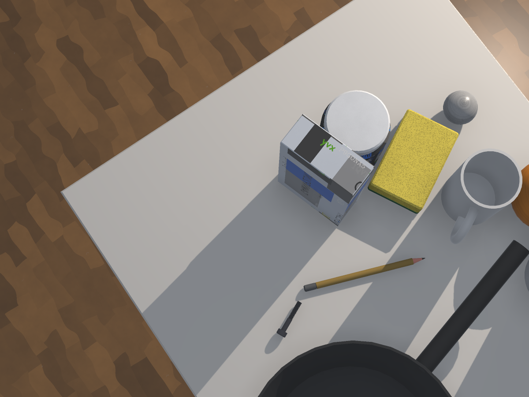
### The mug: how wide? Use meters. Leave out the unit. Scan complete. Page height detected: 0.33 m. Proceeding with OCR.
0.062

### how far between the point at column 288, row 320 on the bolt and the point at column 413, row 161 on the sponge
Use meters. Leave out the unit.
0.23

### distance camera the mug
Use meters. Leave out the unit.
1.008

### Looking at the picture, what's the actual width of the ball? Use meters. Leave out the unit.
0.039

